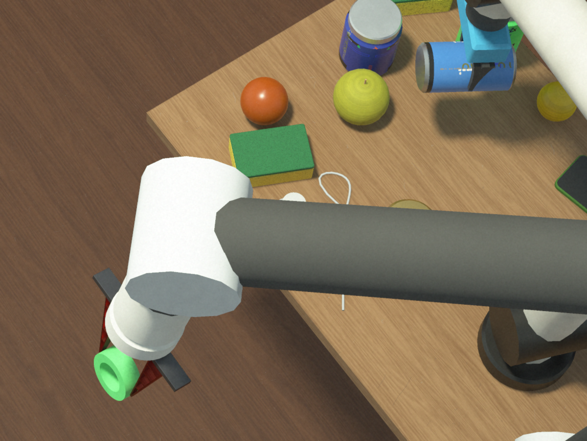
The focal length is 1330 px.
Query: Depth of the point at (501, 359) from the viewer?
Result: 171.2 centimetres
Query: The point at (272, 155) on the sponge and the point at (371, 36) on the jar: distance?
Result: 21.2 centimetres
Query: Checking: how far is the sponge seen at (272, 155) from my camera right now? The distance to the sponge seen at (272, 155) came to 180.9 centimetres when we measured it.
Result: 180.9 centimetres
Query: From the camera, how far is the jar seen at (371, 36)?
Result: 182.6 centimetres
